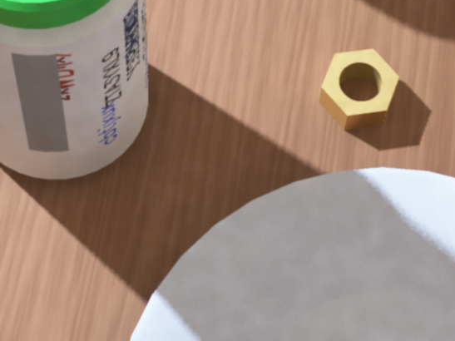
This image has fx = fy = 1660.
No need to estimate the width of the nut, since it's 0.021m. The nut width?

0.021m

